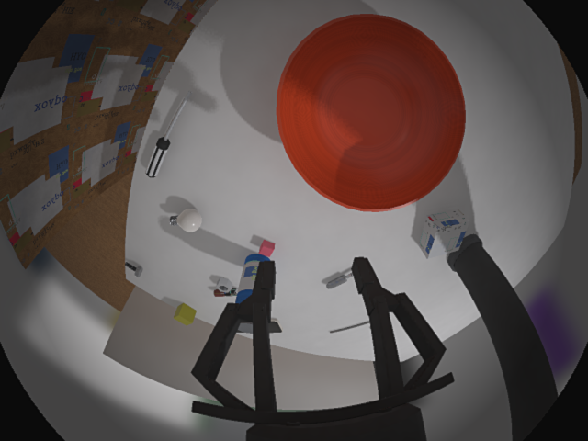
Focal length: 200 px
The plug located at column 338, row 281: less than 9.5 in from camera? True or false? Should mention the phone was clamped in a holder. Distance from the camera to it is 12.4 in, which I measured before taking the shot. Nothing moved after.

false

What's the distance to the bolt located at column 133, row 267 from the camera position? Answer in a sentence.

The camera is separated from the bolt located at column 133, row 267 by 12.3 in.

